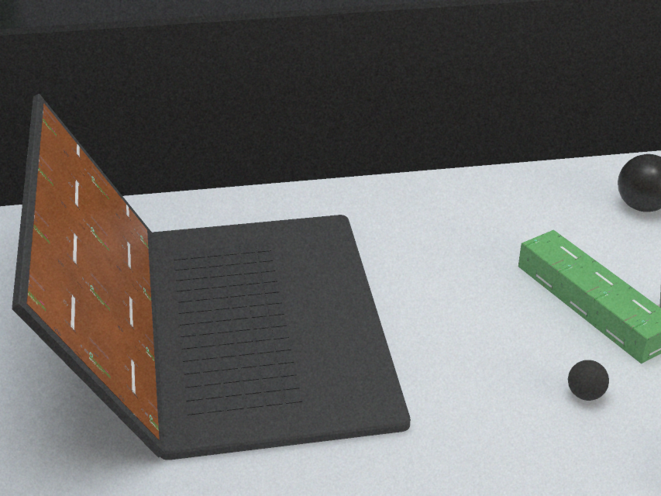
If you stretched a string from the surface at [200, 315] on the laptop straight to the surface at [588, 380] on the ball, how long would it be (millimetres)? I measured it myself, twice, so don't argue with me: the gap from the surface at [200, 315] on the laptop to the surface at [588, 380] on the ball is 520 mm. 520
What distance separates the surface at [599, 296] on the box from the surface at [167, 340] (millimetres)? 583
